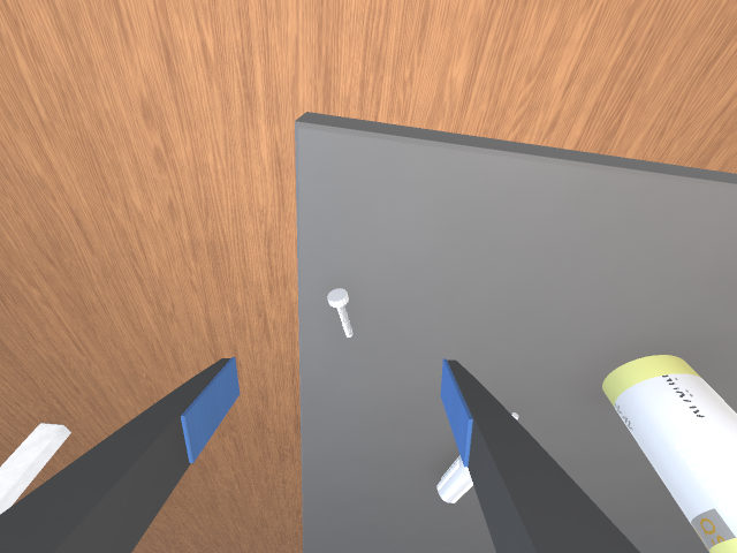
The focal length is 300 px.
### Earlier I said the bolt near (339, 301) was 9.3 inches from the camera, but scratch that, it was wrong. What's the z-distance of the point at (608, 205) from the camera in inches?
5.7 inches

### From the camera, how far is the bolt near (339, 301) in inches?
6.7 inches

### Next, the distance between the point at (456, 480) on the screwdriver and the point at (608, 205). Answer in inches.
10.9 inches

